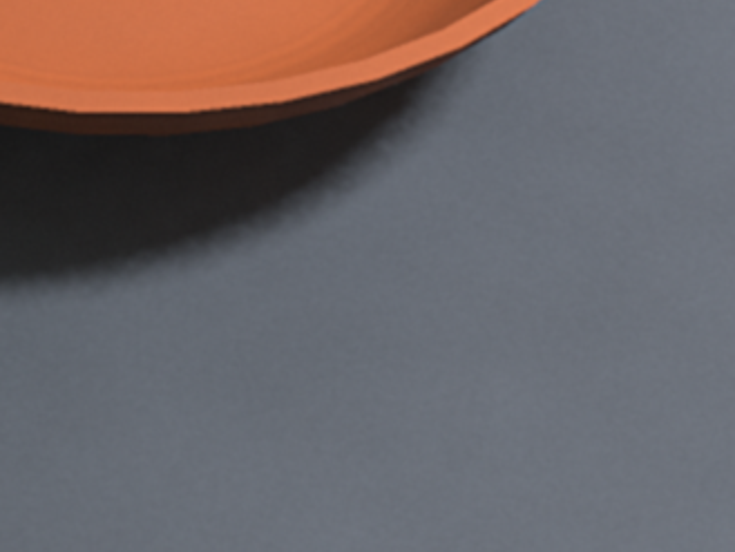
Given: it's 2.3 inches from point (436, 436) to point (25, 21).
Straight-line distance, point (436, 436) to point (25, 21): 2.3 inches.
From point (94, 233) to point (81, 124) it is 0.6 inches.
